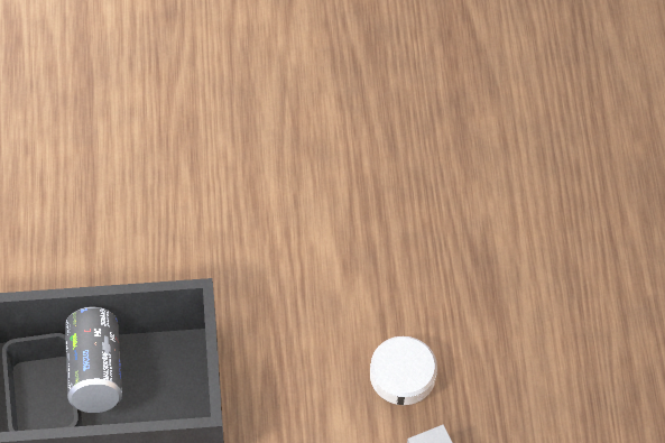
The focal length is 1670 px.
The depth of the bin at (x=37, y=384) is 2.13 m.
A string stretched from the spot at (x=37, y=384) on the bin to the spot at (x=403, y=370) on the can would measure 0.47 m.
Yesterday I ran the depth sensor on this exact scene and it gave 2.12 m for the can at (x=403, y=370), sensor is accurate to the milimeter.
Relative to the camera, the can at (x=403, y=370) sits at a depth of 2.12 m.
